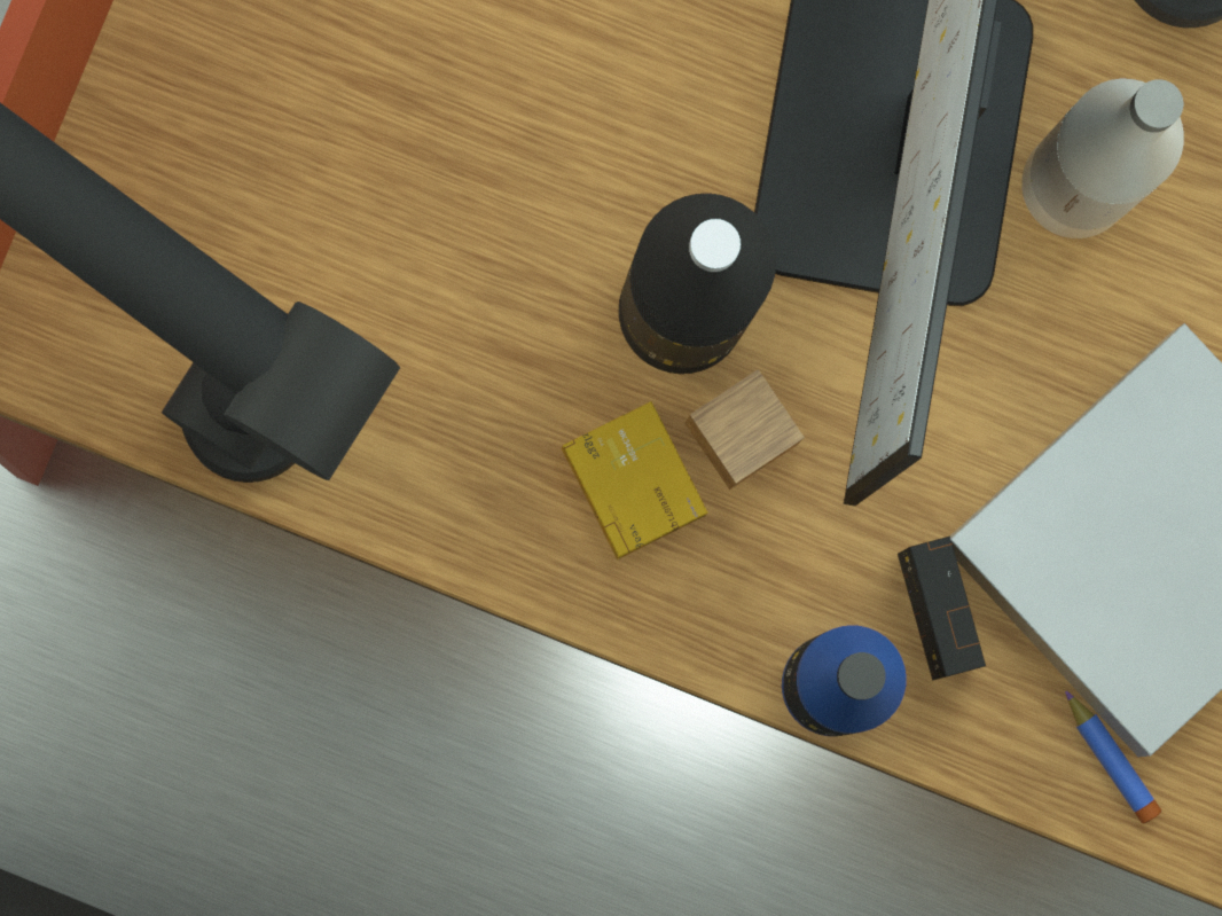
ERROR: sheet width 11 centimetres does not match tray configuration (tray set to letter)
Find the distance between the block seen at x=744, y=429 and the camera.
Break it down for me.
Real span ≈ 6.0 cm
Edges: (706, 454), (781, 404)
Span in pixels = sqrt((781 - 706)^2 + (454 - 404)^2) = 90 px
Focal length ≈ 3810 px
Distance from the camera = focal length * real span / span in pixels = 3810 * 6.0 / 90 = 254.0 cm
